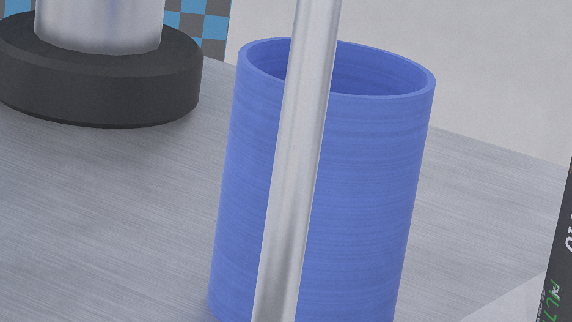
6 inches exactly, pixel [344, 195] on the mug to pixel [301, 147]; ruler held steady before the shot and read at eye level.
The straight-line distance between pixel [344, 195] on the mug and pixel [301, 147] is 6 inches.
